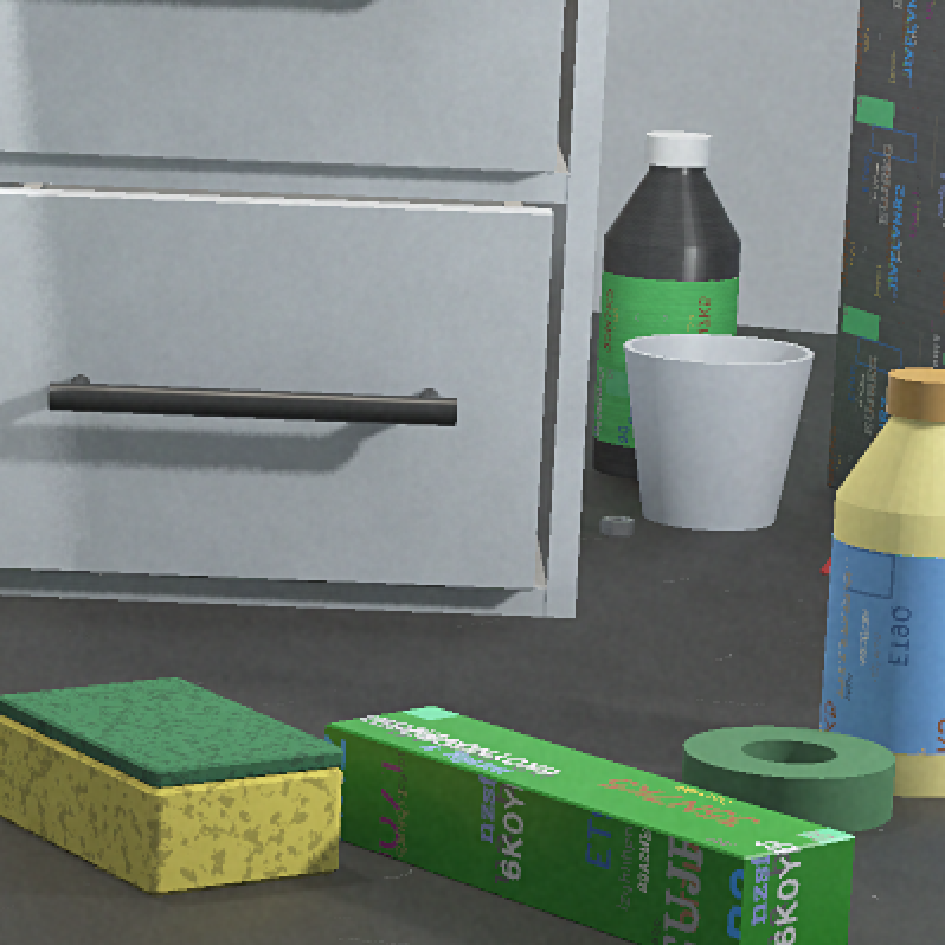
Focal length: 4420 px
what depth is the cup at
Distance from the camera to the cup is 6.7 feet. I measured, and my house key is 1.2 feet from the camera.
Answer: 6.7 feet
